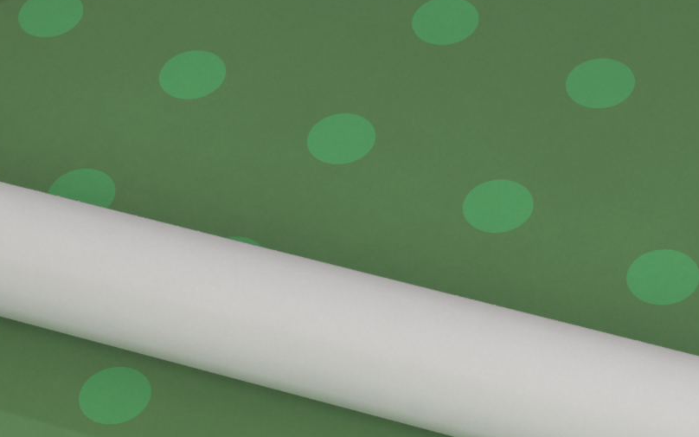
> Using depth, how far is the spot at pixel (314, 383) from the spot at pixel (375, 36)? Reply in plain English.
Around 102 millimeters, point to point.
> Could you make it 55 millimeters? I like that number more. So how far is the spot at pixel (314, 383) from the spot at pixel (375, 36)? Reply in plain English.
Straight line: 102 millimeters.
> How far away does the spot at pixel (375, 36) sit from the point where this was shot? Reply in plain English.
668 millimeters from the camera.
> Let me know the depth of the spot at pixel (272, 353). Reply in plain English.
591 millimeters, roughly.
